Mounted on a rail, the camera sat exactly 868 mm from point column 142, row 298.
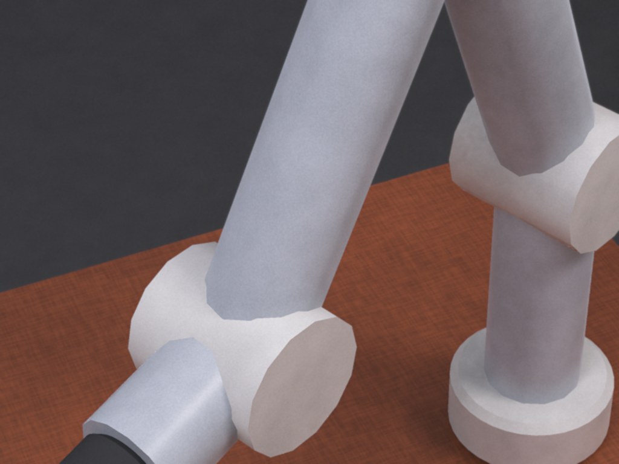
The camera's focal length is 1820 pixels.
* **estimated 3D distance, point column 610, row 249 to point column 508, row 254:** 248 mm
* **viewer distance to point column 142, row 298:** 868 mm
